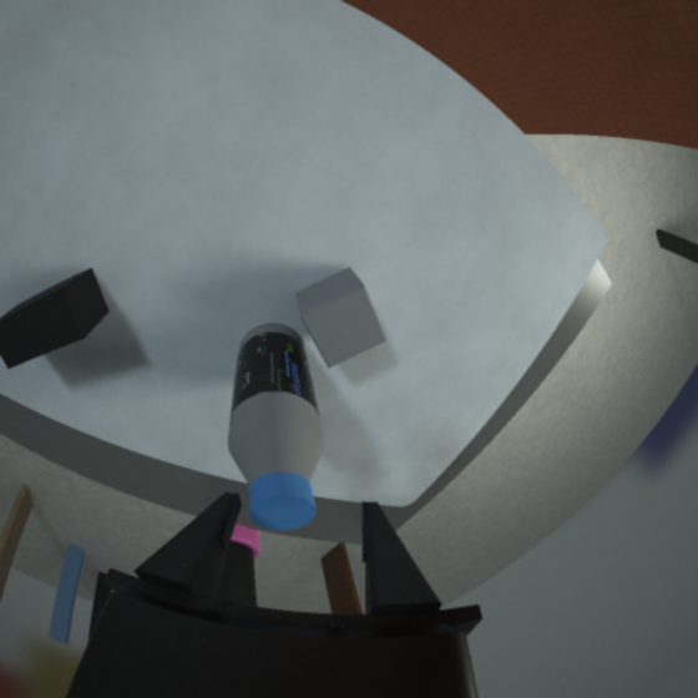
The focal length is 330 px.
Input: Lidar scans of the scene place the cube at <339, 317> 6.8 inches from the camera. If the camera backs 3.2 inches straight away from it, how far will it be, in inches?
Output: 10
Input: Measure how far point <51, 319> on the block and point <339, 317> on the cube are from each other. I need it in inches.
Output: 6.6
